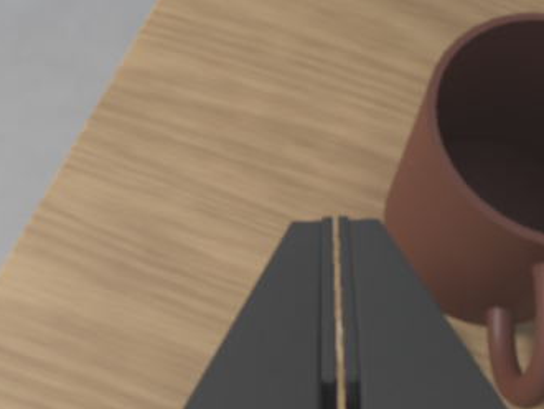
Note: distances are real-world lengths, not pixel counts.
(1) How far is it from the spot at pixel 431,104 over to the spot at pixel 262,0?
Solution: Approx. 151 millimeters
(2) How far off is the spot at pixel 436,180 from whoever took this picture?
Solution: Approx. 212 millimeters
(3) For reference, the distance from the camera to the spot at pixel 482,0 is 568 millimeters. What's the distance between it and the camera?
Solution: 568 millimeters
